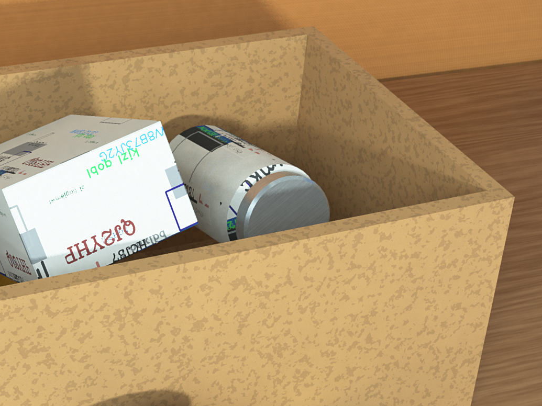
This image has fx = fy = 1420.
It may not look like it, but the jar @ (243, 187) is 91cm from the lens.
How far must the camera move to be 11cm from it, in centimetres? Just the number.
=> 80
